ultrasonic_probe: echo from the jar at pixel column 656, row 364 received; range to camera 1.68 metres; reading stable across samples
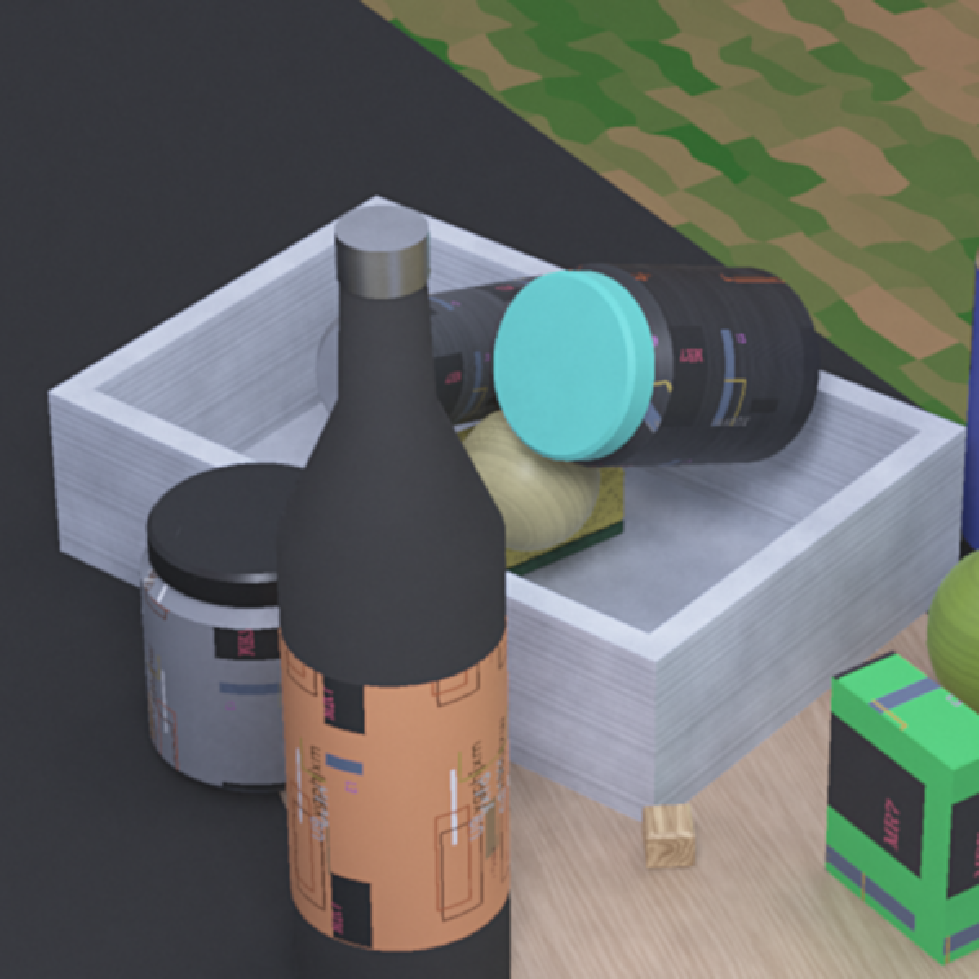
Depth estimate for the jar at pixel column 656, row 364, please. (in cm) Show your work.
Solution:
Depth = 168.0 cm (given)
Answer: 168.0 cm
